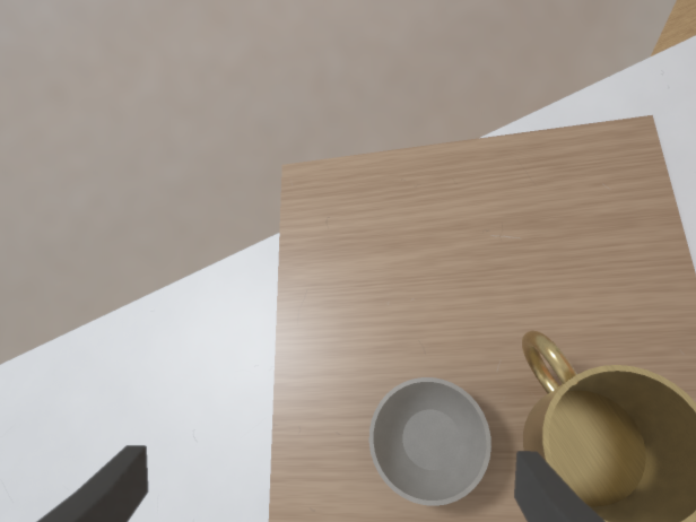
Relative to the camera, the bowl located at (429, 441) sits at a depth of 36 centimeters.
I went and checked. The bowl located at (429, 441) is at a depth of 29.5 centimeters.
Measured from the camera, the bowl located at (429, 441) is 29.5 centimeters away.
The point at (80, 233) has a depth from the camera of 67.2 centimeters.
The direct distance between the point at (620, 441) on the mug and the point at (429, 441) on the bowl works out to 10.4 centimeters.
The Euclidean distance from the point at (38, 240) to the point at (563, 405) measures 65 centimeters.
